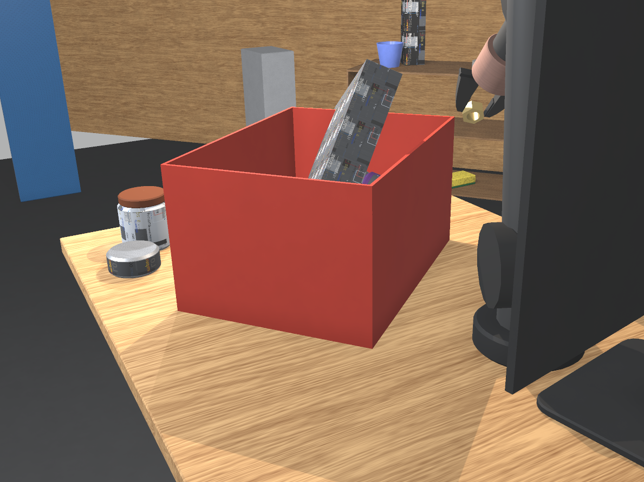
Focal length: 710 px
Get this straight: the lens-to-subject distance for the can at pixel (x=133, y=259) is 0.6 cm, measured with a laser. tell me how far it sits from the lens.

About 112.3 cm, going by the photo. Is 0.6 cm a typo?

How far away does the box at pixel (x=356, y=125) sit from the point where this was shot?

100.5 cm

